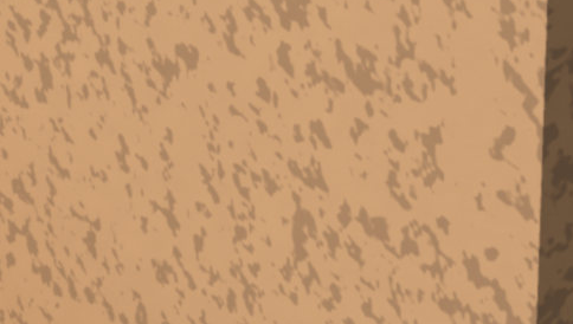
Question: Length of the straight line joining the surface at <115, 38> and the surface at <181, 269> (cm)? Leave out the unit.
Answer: 3.8

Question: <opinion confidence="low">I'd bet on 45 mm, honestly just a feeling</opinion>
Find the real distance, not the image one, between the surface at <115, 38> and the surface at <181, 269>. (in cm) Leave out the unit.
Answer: 3.8

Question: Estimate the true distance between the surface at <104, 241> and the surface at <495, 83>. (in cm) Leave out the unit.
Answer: 12.5

